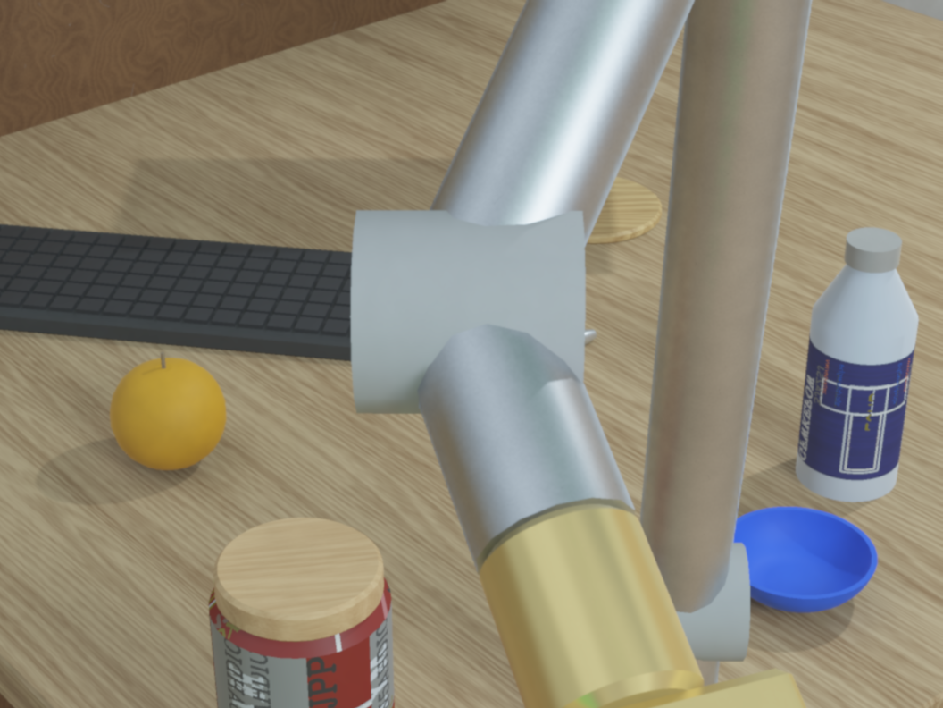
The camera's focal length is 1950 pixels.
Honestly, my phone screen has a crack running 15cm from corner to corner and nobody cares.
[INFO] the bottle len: 16.2cm
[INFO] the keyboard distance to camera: 133.7cm
